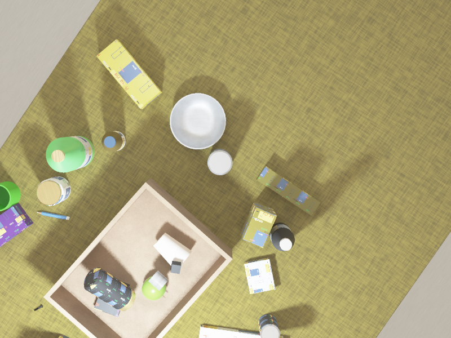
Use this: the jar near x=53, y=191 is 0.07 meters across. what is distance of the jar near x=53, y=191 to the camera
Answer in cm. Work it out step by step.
Physical span = 7.0 cm (from the question)
Edge pixels: (47, 179), (59, 202)
Span in the image = √((59 - 47)² + (202 - 179)²) = 26 px
Focal length ≈ 880 px
Distance = focal length · physical span / span in the image = 880 · 7.0 / 26 = 236.9 cm
